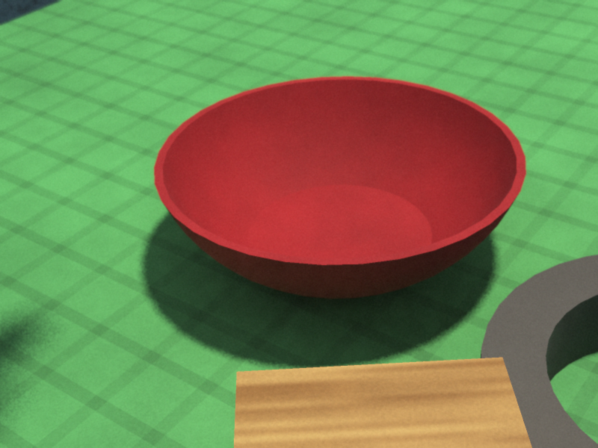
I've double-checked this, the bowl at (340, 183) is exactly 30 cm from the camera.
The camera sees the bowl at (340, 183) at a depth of 30 cm.
